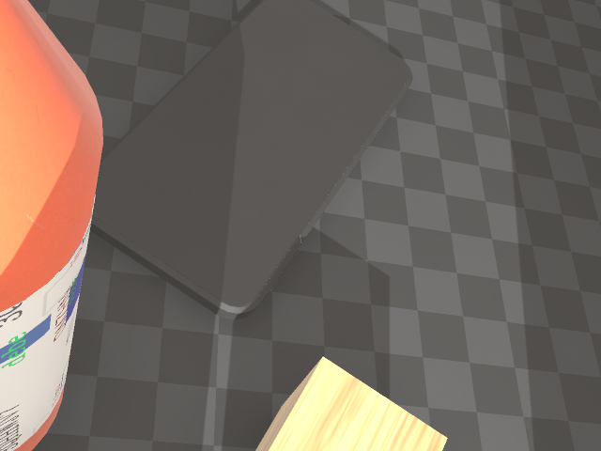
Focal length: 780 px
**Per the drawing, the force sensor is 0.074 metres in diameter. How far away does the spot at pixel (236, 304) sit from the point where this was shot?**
Estimated at 0.263 metres.

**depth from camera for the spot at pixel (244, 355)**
Maybe 0.263 metres.

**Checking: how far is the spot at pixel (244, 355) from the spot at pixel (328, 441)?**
~0.06 metres

